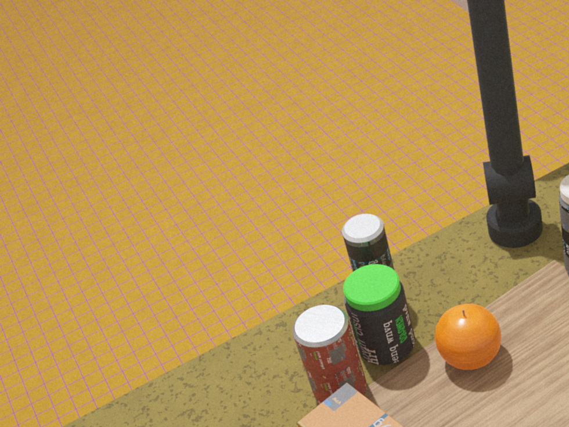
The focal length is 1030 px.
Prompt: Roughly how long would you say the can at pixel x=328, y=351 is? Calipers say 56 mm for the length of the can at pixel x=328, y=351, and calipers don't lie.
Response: 56 mm.

